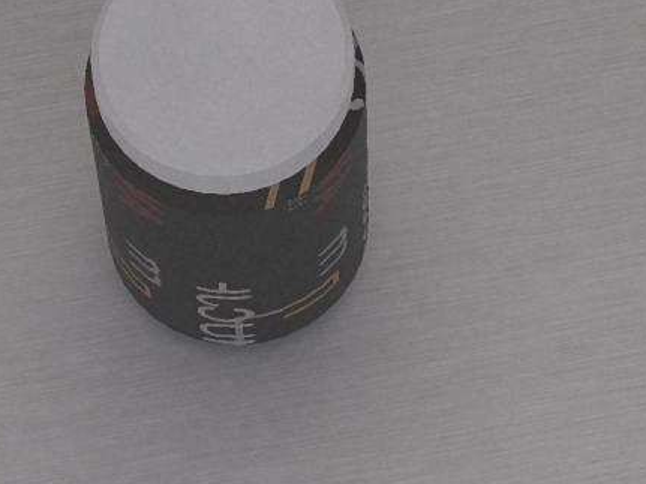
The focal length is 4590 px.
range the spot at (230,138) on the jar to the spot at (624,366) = 5.9 in
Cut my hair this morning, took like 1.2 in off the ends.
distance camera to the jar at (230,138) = 41.3 in
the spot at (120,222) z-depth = 43.5 in
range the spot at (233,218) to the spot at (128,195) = 1.1 in
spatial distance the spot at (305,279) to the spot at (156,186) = 2.6 in
